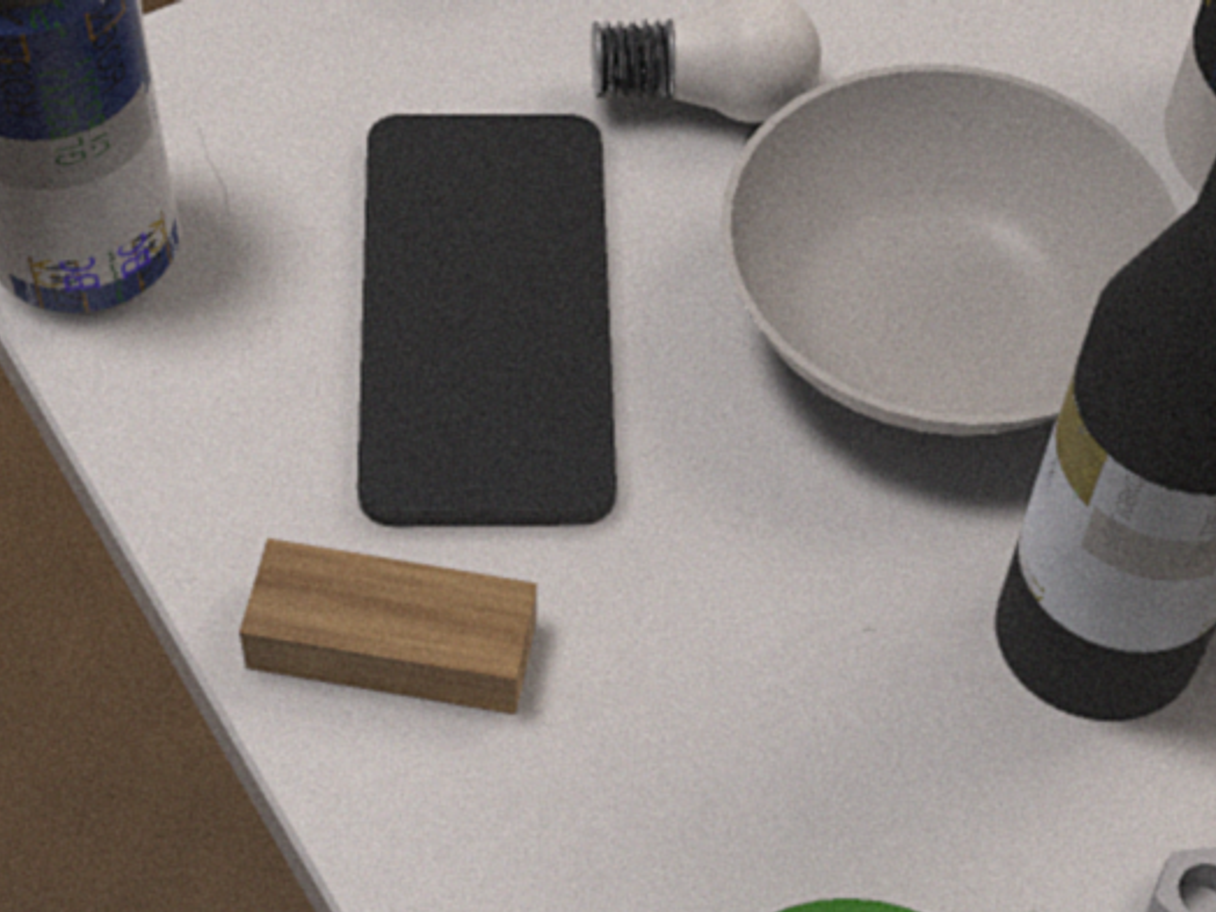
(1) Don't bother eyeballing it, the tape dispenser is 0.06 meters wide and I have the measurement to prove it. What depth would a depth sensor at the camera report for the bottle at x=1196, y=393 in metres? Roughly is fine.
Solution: 0.56
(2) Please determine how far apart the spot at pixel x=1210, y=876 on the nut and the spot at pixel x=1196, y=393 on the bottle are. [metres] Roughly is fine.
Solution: 0.16
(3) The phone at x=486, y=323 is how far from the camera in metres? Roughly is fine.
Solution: 0.74
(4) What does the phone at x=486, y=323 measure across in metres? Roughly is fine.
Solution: 0.08
